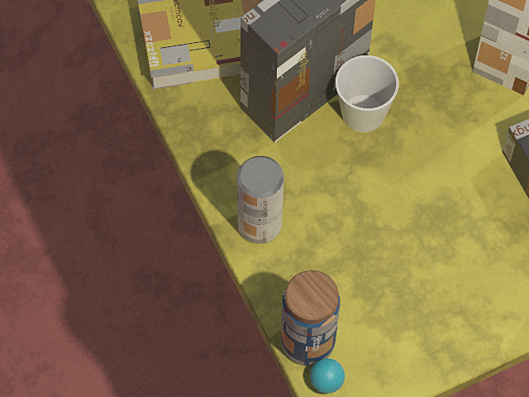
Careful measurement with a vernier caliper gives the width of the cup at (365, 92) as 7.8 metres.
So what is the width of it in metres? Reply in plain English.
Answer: That 7.8 metres doesn't fit this picture. I'd estimate 0.07 metres.
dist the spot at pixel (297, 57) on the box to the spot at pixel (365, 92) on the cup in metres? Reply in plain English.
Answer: 0.19 metres
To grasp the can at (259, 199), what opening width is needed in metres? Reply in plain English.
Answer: Somewhere near 0.05 metres.
